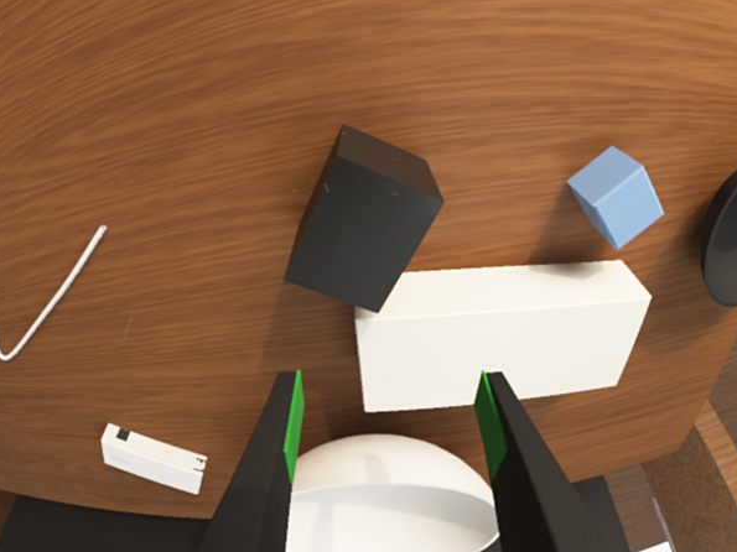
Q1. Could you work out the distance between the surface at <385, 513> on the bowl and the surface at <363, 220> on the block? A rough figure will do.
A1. 32 cm

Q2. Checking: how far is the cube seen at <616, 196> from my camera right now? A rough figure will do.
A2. 17 cm

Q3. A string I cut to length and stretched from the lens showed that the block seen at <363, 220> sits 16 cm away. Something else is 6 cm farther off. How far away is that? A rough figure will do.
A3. 22 cm

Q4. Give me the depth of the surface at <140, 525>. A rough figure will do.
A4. 65 cm

